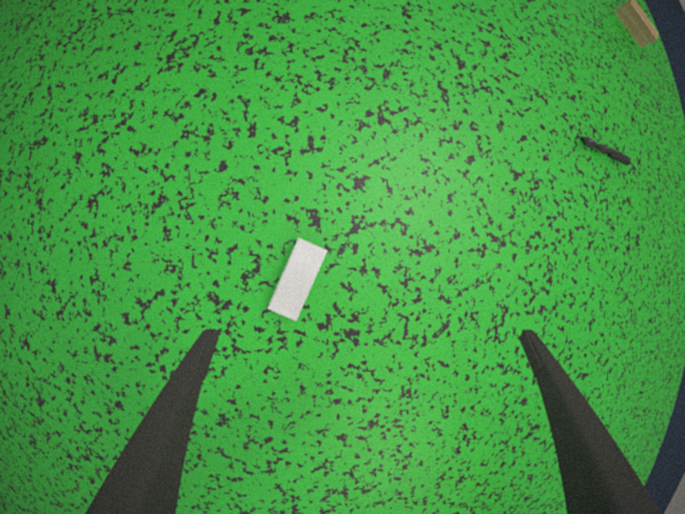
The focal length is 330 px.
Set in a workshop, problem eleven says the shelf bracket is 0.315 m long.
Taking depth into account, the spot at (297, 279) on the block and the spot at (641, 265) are 0.409 m apart.
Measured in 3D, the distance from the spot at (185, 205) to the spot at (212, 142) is 0.05 m.
